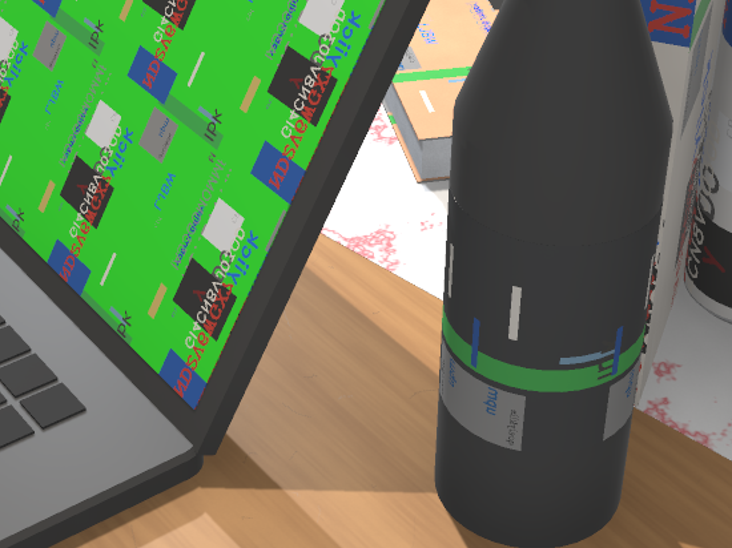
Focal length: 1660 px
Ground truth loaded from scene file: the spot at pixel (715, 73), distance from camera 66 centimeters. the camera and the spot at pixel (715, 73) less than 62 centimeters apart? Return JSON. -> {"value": false}
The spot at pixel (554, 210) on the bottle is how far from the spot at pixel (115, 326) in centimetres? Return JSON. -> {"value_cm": 21.8}
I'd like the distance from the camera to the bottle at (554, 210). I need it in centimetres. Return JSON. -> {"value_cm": 51.1}
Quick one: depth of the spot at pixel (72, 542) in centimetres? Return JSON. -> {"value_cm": 59.8}
